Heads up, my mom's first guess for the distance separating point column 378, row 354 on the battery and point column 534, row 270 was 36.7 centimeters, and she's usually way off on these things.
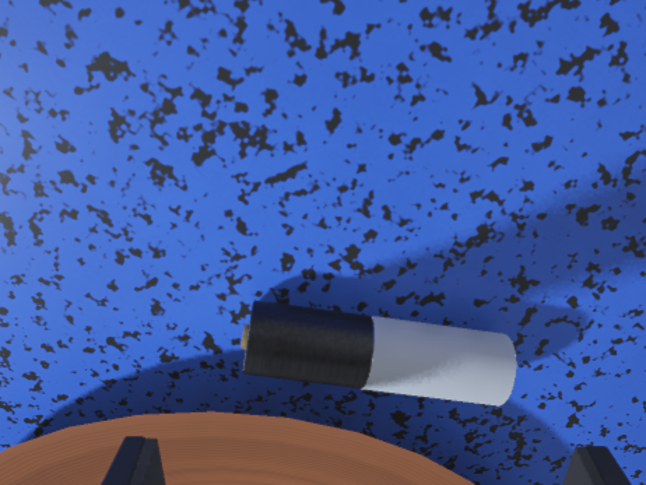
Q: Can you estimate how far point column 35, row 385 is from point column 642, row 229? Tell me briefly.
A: They're about 16.4 centimeters apart.
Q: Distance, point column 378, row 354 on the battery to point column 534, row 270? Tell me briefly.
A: My estimate is 4.5 centimeters.
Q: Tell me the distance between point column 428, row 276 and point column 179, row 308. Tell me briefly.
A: Close to 6.4 centimeters.
